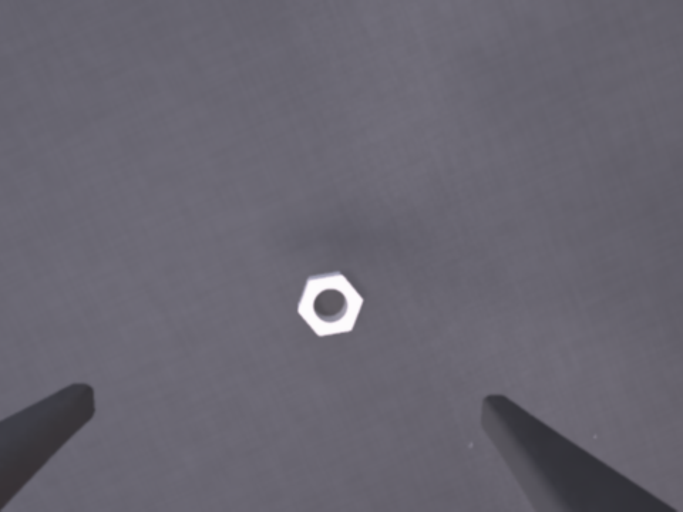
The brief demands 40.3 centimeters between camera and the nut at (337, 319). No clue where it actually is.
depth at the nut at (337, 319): 32.3 centimeters.
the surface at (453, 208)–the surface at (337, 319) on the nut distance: 11.5 centimeters.
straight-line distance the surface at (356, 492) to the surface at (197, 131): 29.4 centimeters.
